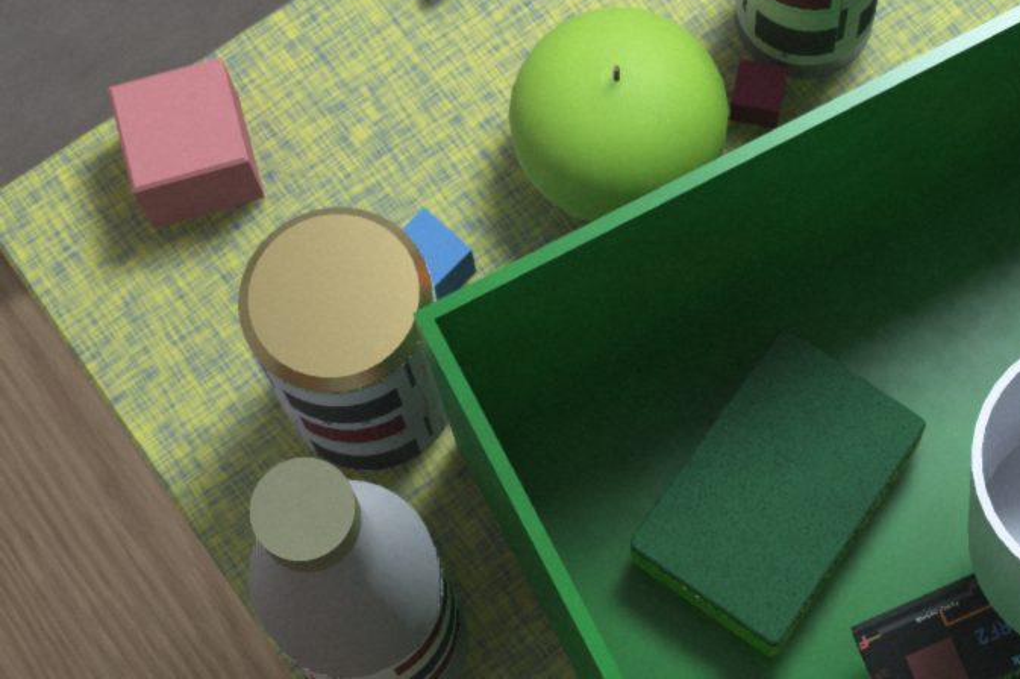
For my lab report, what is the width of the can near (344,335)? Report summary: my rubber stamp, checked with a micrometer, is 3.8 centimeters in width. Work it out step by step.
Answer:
Distance ≈ 85.7 cm
Edges: (269, 380), (436, 296)
Size in the image = sqrt((436 - 269)^2 + (380 - 296)^2) = 187 px
Focal length ≈ 2530 px
Actual size = distance * size in the image / focal length = 85.7 * 187 / 2530 = 6.3 cm
